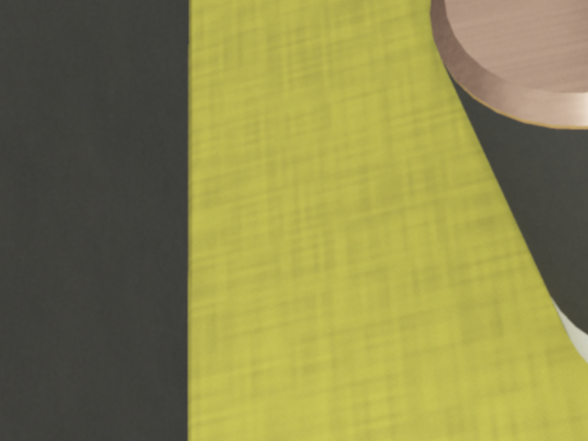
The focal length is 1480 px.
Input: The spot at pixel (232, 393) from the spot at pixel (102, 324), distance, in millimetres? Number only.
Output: 366
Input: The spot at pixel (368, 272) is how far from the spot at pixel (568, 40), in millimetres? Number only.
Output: 149
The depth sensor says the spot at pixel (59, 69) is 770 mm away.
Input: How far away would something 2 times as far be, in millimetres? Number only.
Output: 1540
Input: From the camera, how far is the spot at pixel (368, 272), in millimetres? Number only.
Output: 395
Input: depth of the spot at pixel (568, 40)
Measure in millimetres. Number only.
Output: 256
